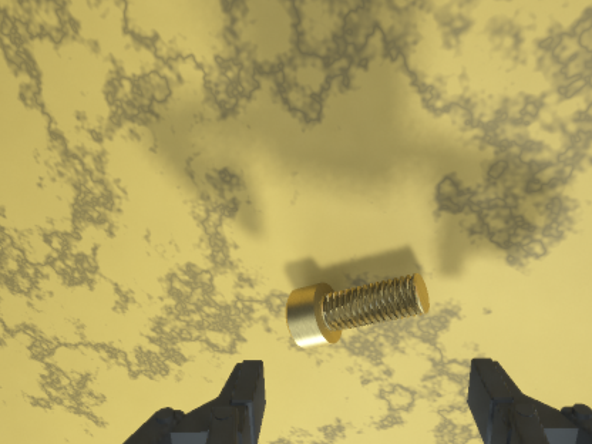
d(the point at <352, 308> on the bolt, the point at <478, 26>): 104 mm
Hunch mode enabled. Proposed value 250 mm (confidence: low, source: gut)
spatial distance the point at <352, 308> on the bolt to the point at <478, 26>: 104 mm
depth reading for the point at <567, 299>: 164 mm
